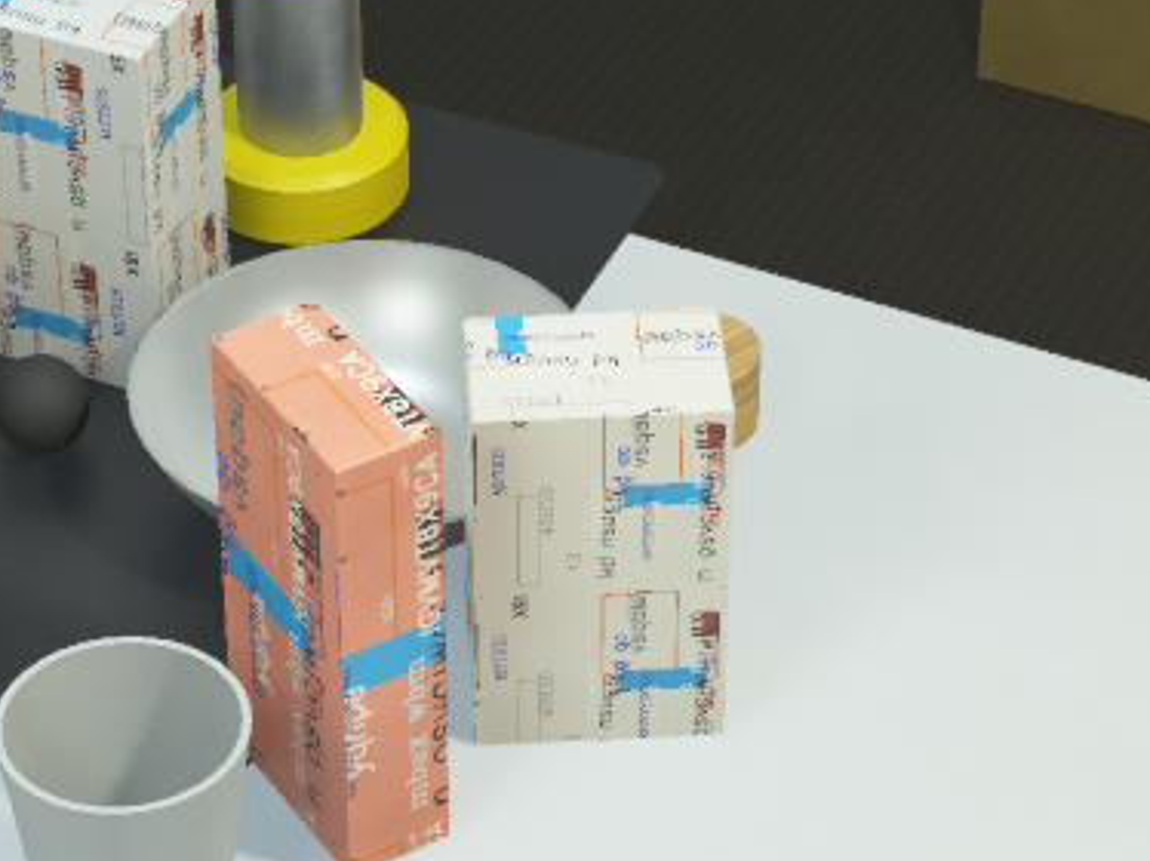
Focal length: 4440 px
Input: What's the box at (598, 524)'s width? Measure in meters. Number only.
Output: 0.09
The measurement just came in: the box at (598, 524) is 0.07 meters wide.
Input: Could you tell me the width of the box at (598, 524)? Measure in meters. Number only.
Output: 0.07
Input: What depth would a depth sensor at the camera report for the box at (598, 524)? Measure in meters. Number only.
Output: 1.17
